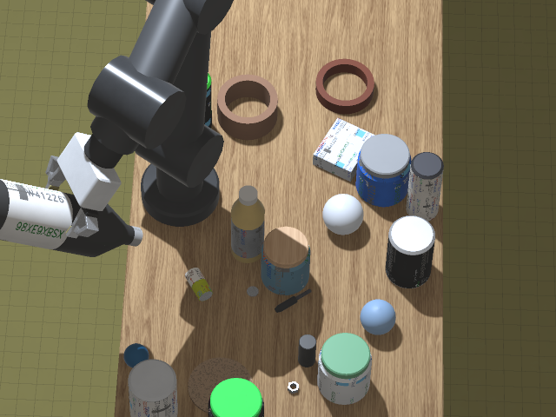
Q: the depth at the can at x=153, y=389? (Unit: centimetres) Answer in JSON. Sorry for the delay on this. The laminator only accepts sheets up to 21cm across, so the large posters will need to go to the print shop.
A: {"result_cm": 382}
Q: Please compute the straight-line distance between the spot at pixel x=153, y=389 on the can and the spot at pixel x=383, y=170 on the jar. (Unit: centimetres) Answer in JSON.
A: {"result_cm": 55}
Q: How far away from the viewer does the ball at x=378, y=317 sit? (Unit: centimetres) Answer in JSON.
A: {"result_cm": 397}
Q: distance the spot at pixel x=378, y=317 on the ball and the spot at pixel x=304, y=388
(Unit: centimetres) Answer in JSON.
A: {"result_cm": 16}
